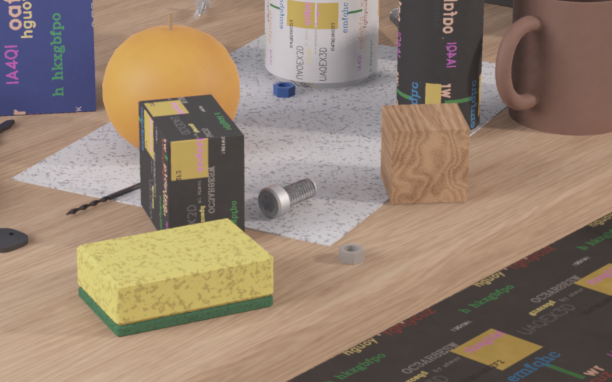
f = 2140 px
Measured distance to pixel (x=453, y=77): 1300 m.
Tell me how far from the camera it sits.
That 1300 m doesn't fit this picture. I'd estimate 1321mm.
